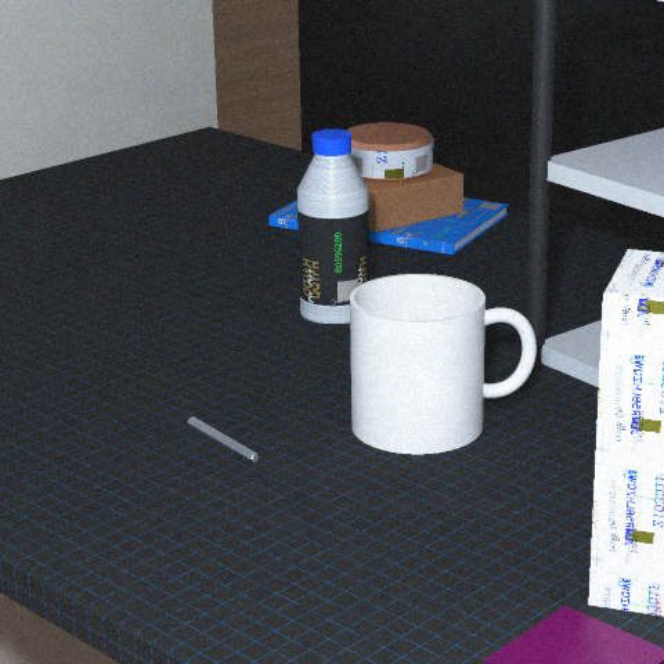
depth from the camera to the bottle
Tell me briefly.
The bottle sits 126.3 cm from the camera.
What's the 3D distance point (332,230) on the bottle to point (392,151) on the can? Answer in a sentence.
A straight line from point (332,230) on the bottle to point (392,151) on the can would be 22.2 cm long.
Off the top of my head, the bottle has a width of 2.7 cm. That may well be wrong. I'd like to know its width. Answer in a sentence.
The span of the bottle from edge to edge is 5.4 cm.
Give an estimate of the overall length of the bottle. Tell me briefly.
Along its longest axis, the bottle measures 15 cm.
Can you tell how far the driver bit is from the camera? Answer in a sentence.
Along the camera's viewing axis, the driver bit is 108.9 cm out.
